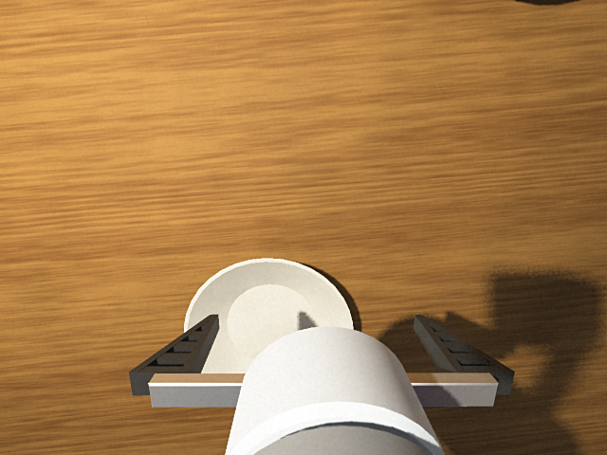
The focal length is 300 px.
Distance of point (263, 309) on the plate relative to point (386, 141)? 177 millimeters
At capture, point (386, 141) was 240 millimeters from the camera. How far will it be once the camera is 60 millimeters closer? 180 millimeters
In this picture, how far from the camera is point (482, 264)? 268 millimeters
